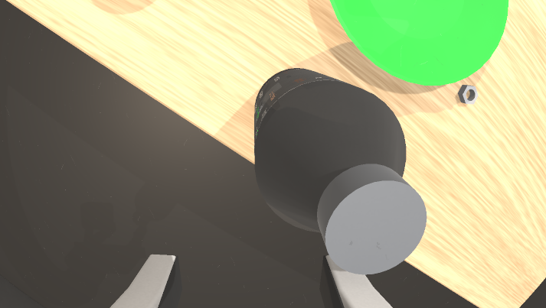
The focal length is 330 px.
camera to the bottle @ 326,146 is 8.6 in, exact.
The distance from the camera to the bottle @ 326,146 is 8.6 in.
